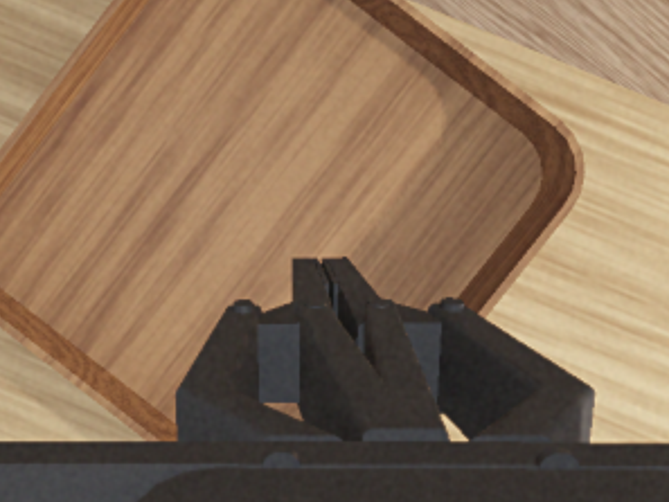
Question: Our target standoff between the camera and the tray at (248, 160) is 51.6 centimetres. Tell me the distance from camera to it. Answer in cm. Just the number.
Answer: 27.2

